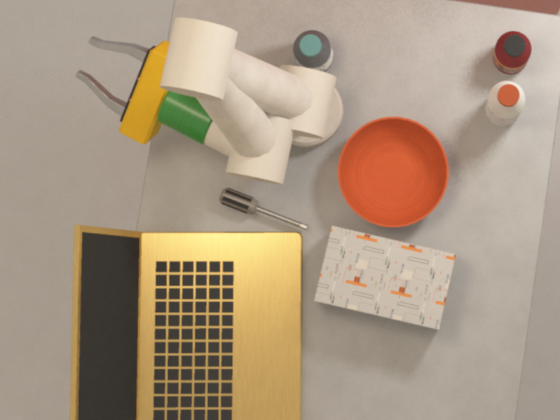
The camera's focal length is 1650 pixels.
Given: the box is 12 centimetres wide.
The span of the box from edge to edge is 12 centimetres.
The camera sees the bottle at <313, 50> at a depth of 260 centimetres.
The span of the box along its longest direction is 20 centimetres.
